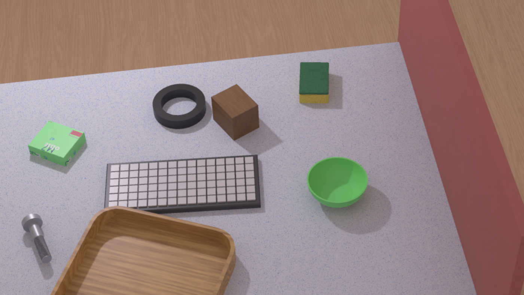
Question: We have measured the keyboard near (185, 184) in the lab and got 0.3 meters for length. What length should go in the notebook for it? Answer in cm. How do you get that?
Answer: Physical span = 30.0 cm (given)
There's nothing to calculate: the length is 30.0 cm.
